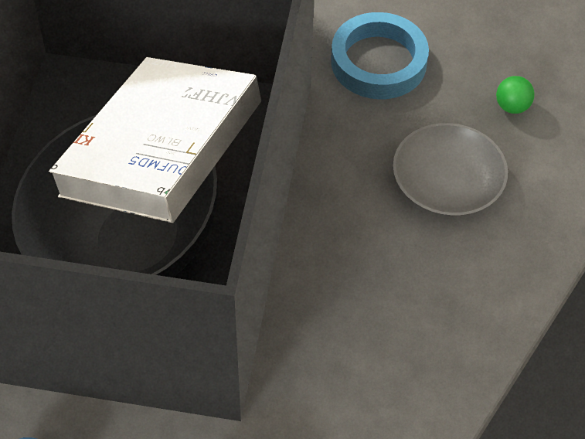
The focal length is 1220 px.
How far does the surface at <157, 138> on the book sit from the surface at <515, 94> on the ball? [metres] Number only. 0.402
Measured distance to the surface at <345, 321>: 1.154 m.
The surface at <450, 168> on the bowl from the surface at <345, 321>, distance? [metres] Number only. 0.211
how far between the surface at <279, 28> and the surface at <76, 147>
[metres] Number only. 0.268
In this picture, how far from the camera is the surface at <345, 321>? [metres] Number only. 1.154
